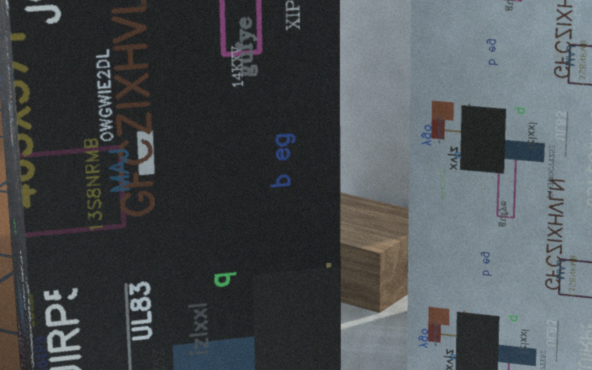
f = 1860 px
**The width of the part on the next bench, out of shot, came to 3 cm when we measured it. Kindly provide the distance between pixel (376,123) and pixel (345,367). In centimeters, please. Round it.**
9

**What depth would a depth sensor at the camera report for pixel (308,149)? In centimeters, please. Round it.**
41

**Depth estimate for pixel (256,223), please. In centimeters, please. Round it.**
41

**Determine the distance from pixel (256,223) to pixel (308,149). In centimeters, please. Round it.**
2

